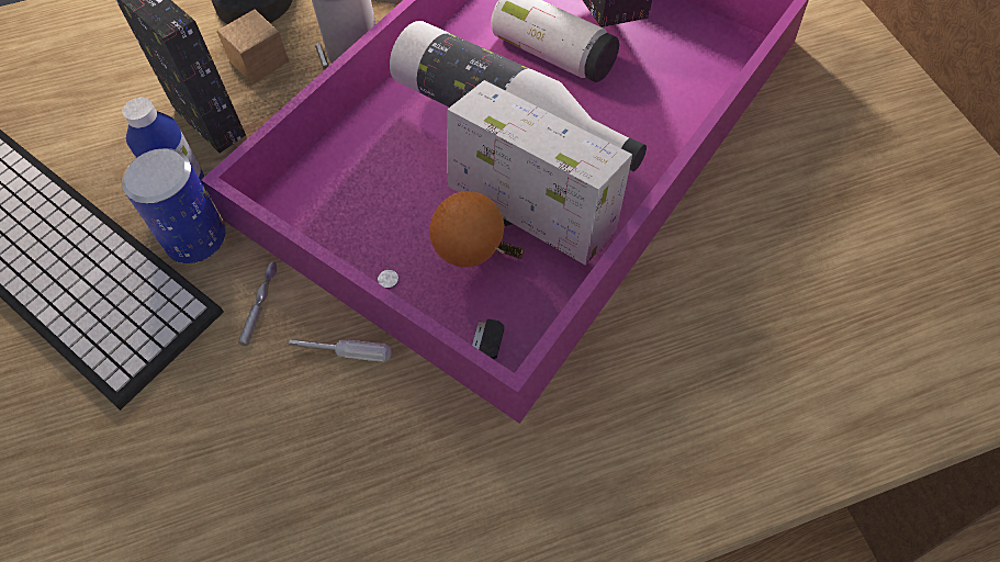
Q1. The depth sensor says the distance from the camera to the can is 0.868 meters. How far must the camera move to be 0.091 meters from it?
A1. 0.777 meters

